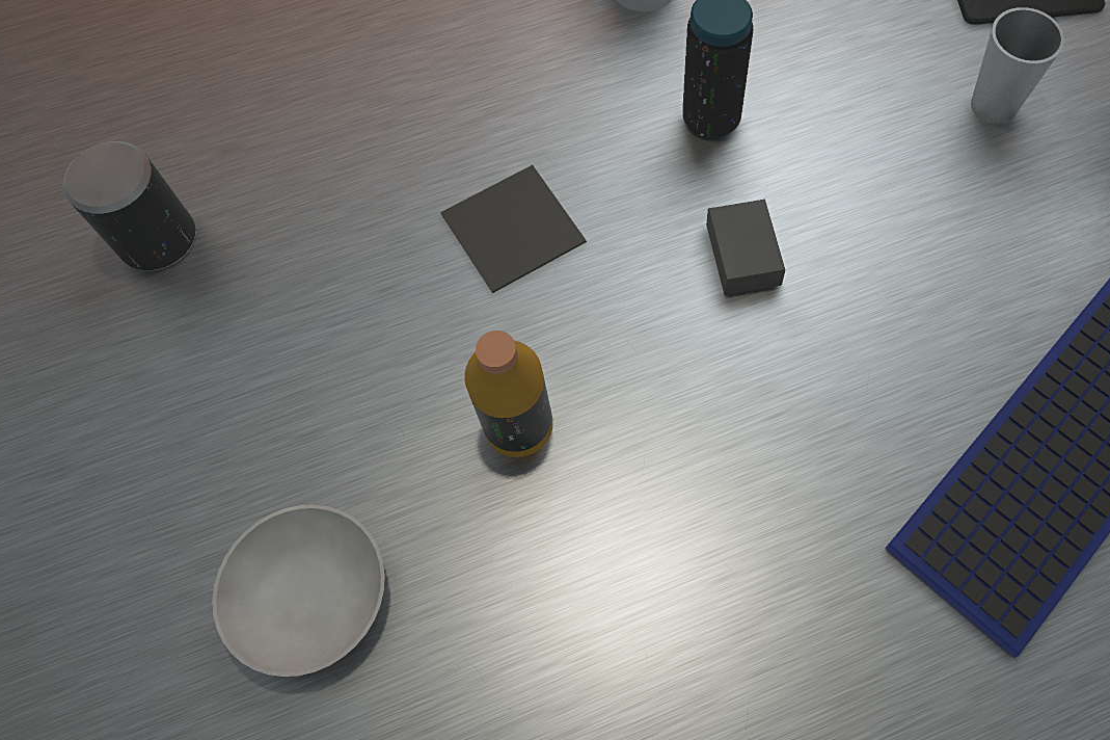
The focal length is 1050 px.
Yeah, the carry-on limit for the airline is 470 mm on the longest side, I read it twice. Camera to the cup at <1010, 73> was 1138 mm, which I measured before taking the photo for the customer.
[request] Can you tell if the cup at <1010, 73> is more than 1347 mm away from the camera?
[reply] no
